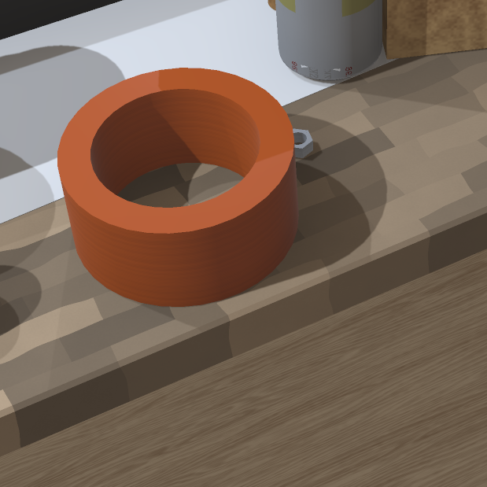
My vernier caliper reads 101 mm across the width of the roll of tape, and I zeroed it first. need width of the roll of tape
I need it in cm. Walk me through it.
Real size = 10.1 cm (your figure)
There's nothing to calculate: the width is 10.1 cm.
